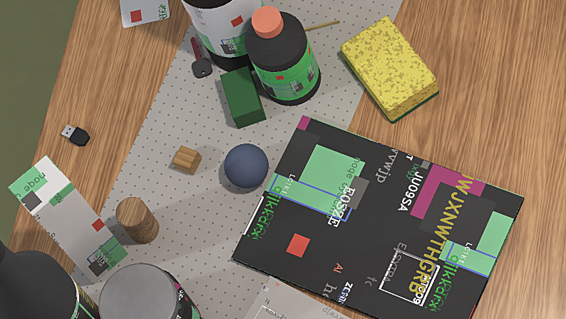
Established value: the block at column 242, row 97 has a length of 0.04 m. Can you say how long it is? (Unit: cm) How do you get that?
Physical size = 4.0 cm (from the question)
Answer: 4.0 cm
